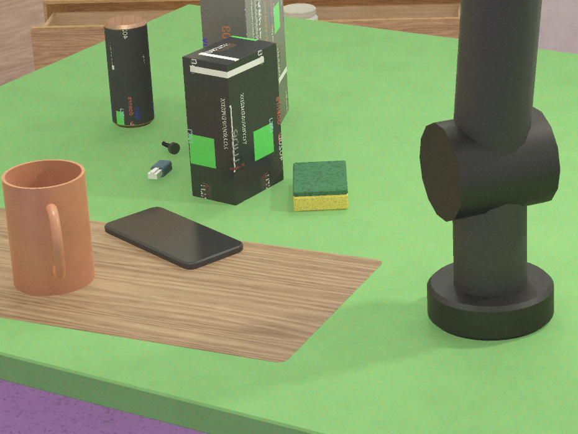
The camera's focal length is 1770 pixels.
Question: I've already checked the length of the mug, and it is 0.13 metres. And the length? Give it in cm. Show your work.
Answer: Real size = 13.0 cm (given)
So the length is 13.0 cm.
